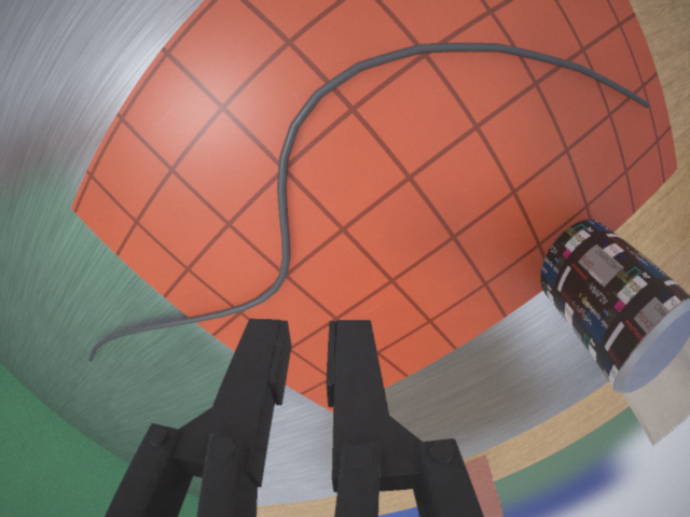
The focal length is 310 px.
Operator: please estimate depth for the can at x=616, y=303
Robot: 125 millimetres.
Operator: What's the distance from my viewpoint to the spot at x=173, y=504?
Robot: 42 millimetres.
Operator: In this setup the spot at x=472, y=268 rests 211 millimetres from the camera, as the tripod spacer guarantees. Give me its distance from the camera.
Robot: 211 millimetres.
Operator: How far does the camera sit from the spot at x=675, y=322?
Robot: 96 millimetres.
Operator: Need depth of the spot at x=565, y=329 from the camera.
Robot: 254 millimetres.
